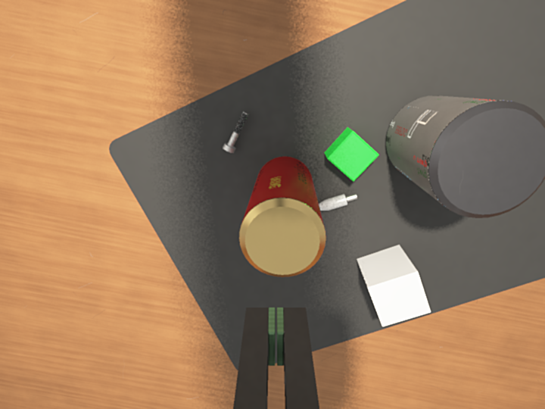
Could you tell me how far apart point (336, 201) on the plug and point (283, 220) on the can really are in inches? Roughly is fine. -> 5
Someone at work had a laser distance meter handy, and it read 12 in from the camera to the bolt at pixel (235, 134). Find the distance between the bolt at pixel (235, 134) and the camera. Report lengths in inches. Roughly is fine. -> 12
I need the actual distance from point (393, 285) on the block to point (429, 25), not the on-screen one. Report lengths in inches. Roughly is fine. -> 8
